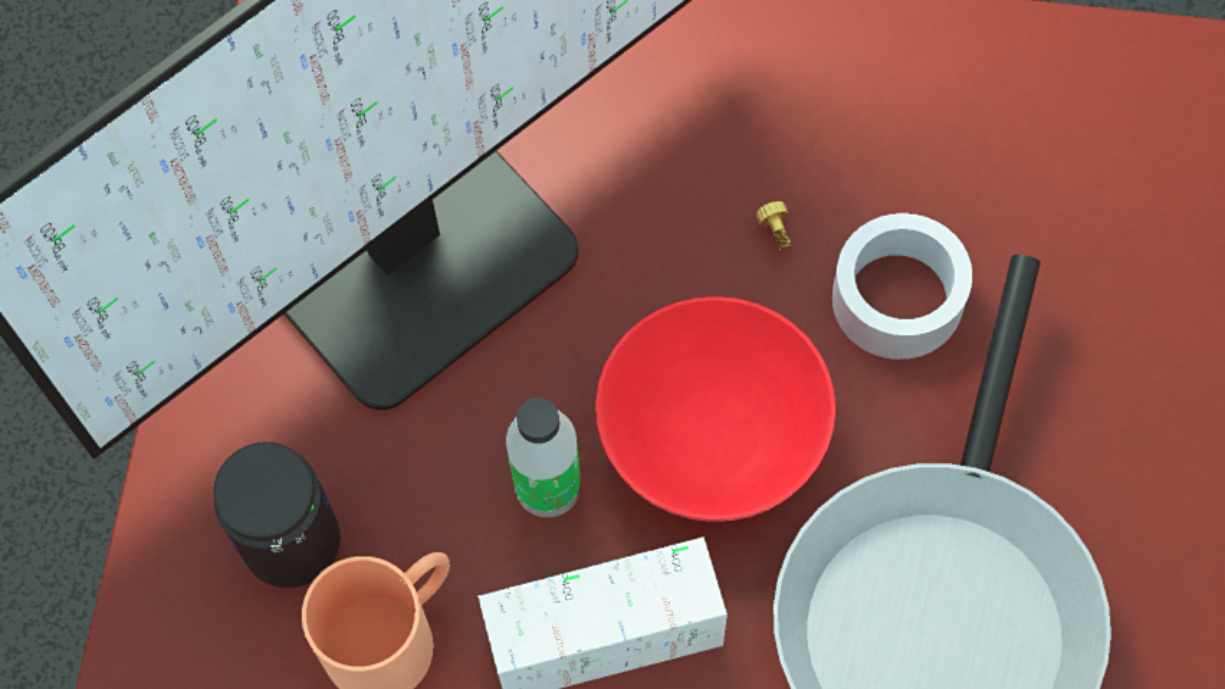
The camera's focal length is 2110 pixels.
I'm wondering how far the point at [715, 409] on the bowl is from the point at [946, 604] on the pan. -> 23 cm
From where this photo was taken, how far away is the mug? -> 160 cm
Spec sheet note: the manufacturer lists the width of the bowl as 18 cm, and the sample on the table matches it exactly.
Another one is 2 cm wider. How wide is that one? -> 20 cm
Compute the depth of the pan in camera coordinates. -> 163 cm
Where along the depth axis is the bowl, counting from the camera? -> 169 cm
